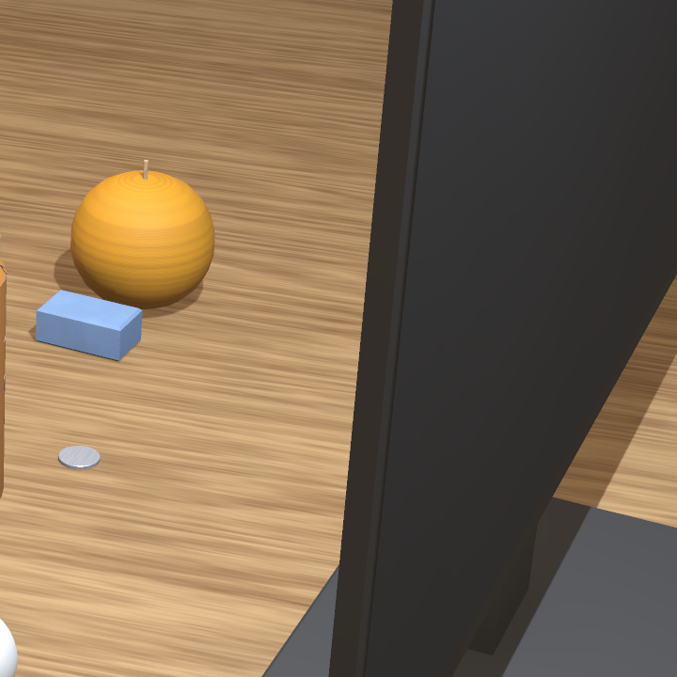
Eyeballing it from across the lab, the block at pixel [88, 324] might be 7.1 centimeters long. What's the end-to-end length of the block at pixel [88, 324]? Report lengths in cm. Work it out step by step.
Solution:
Depth ≈ 116.8 cm
Opposite edges: (37, 313), (140, 337)
Span in the image = √((140 - 37)² + (337 - 313)²) = 106 px
Focal length ≈ 2250 px
Physical span = depth × span in the image / focal length = 116.8 × 106 / 2250 = 5.5 cm
